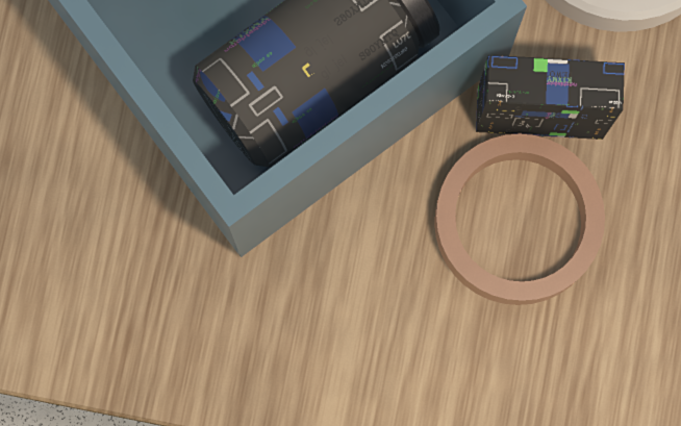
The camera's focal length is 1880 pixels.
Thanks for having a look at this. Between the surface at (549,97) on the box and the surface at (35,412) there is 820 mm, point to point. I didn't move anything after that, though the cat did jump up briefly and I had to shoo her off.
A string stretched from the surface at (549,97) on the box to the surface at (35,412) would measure 820 mm.
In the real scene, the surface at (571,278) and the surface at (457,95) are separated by 105 mm, point to point.
